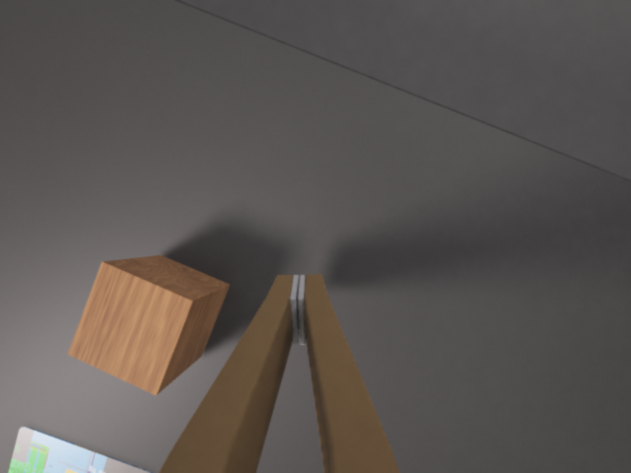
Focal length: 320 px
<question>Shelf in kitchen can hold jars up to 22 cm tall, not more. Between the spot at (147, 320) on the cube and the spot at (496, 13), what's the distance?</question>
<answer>132.3 cm</answer>
